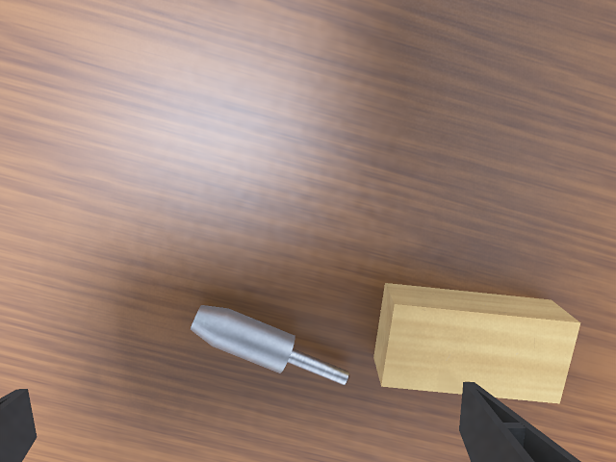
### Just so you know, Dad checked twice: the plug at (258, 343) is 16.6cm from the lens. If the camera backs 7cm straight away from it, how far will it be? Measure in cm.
23.6

